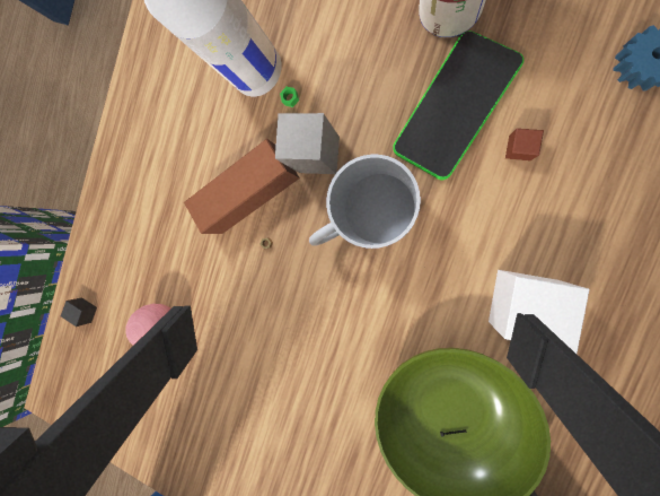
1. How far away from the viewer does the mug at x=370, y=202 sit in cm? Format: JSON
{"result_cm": 34.3}
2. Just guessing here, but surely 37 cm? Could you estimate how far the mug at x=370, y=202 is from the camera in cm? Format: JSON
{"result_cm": 34.3}
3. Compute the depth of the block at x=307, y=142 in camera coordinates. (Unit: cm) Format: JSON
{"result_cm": 29.1}
